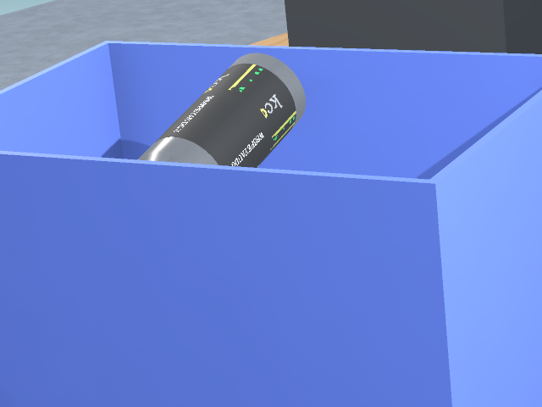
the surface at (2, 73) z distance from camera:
5717 millimetres
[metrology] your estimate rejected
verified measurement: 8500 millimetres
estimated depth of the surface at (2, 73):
8500 millimetres
